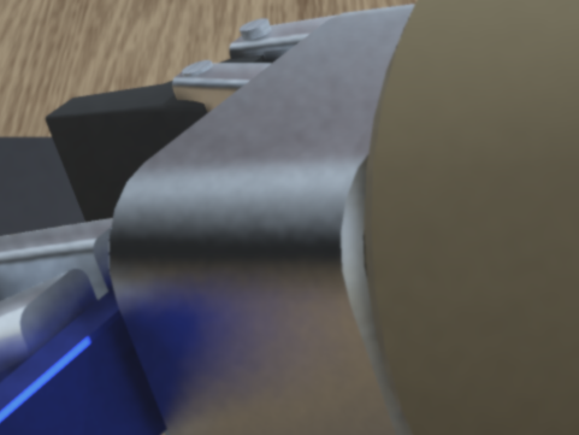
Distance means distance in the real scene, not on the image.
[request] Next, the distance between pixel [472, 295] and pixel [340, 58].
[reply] Around 5.4 centimeters.
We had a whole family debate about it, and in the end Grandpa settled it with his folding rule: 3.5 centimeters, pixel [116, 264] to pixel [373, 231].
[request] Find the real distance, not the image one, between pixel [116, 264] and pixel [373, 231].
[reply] 3.5 centimeters.
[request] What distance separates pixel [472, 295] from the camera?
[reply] Around 16.3 centimeters.
